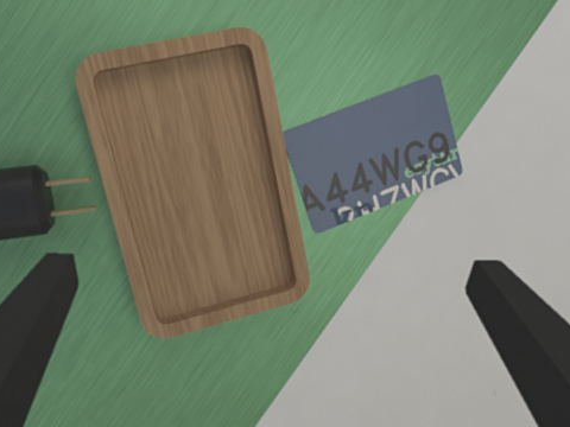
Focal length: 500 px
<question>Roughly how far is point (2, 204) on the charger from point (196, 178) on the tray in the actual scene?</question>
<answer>80 mm</answer>
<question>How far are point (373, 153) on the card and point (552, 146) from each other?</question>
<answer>106 mm</answer>
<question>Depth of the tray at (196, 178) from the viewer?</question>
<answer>225 mm</answer>
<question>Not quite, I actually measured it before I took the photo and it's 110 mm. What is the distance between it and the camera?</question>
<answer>110 mm</answer>
